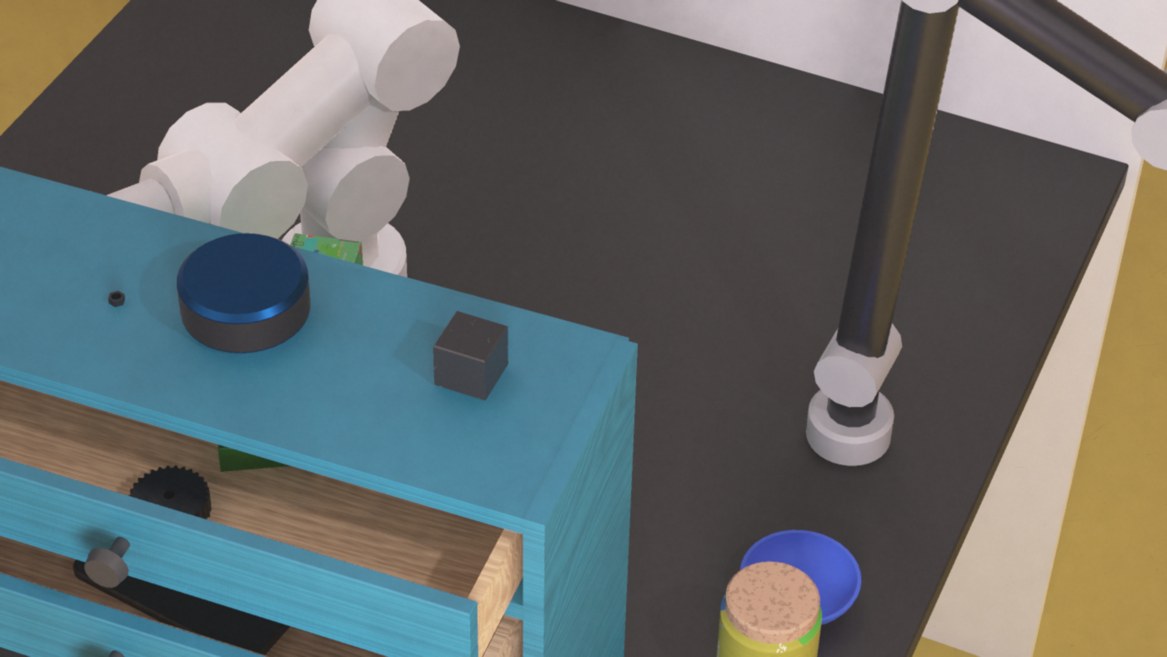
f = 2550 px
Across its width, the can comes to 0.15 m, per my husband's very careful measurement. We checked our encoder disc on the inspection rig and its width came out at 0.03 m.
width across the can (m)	0.15
